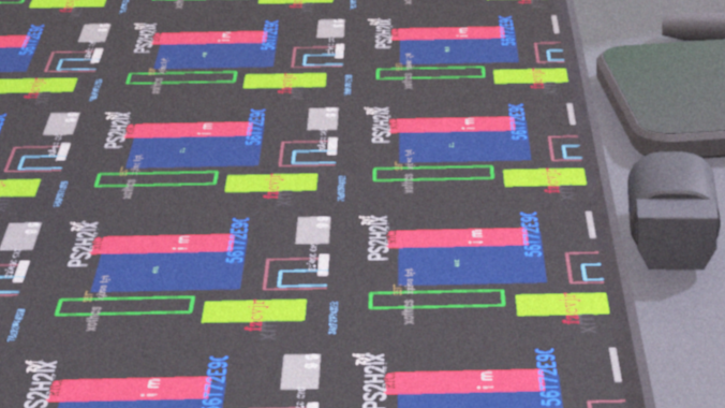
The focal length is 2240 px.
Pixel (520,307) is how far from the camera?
roughly 246.9 centimeters

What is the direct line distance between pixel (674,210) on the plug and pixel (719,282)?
roughly 2.2 centimeters

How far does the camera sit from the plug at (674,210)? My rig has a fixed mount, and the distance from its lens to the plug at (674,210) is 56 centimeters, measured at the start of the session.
56 centimeters

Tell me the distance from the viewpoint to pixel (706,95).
roughly 65.1 centimeters

